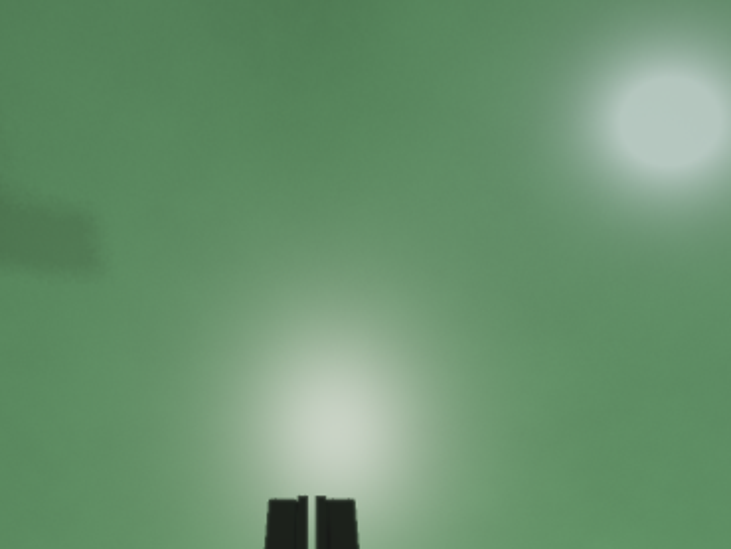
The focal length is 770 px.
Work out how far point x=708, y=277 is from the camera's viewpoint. 18.9 centimetres
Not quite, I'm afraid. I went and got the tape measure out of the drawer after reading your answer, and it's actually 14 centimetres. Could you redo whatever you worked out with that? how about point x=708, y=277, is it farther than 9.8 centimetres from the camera yes
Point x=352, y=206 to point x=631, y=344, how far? 5.7 centimetres
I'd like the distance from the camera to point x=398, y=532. 15.6 centimetres
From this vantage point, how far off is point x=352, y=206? 13.1 centimetres
